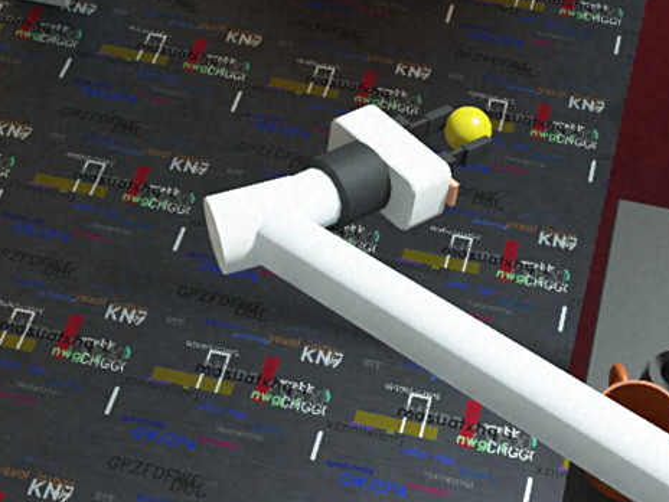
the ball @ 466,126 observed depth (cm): 140.2
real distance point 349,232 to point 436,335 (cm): 159.3
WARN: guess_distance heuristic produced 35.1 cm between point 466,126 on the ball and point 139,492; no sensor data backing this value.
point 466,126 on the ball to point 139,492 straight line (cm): 121.2
